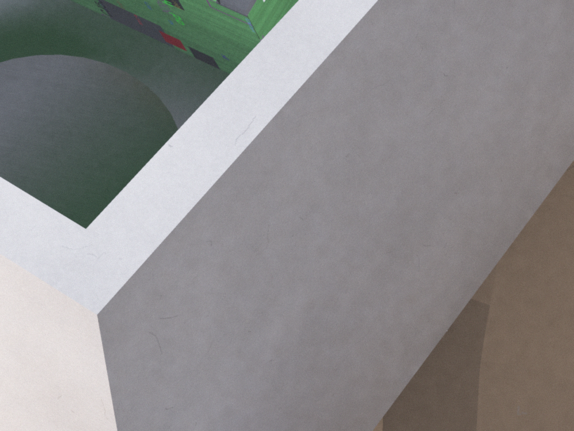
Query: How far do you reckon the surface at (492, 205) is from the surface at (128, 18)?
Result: Roughly 5.1 inches.
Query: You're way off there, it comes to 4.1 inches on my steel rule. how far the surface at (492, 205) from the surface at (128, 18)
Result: 4.1 inches.
